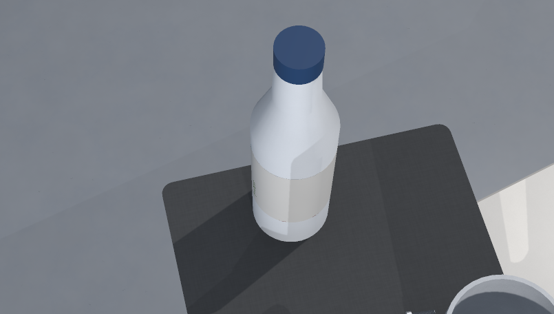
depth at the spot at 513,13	156.7 cm.
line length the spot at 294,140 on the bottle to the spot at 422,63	95.8 cm.
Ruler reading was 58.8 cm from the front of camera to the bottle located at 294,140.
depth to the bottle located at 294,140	58.8 cm.
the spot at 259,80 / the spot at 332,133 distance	88 cm.
